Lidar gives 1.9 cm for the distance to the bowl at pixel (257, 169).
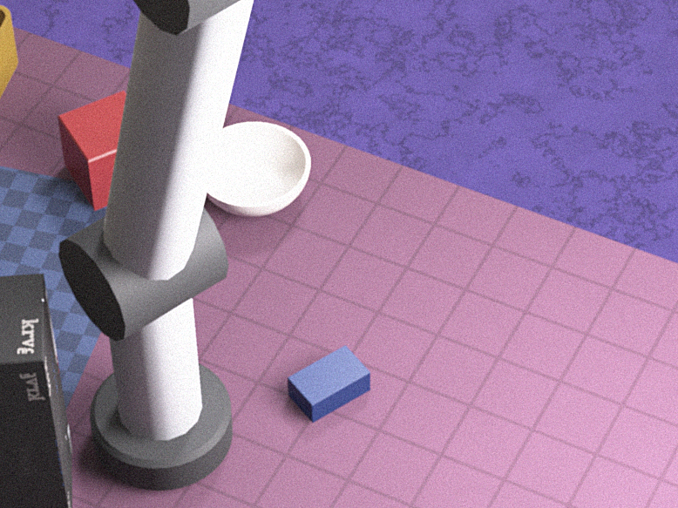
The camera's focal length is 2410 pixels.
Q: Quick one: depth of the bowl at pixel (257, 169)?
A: 1.9 cm can't be right. It looks like about 1.91 m.
